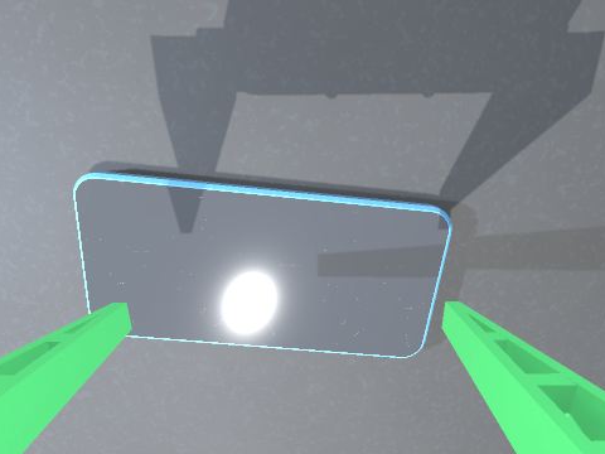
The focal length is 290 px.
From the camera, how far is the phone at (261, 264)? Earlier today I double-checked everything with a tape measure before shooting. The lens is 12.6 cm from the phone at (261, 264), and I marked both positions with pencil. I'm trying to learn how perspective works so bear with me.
12.6 cm
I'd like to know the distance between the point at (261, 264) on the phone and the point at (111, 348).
5.7 cm
